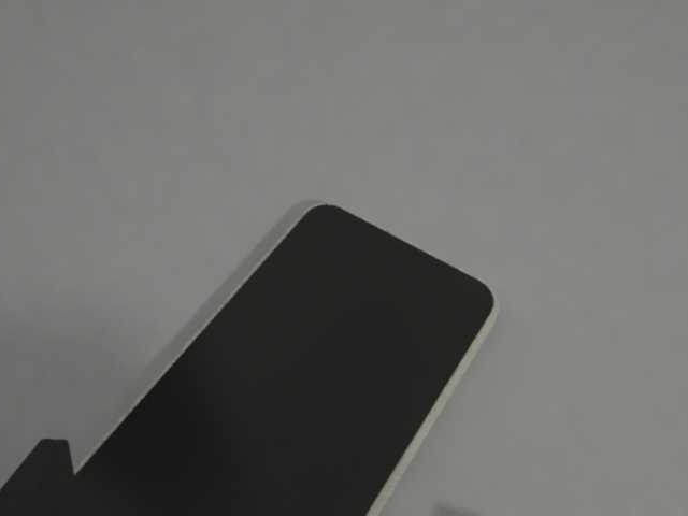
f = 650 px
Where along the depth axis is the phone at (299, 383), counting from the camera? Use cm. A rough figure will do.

Somewhere near 19 centimeters.

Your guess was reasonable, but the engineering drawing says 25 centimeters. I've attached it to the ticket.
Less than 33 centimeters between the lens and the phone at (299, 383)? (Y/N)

Y

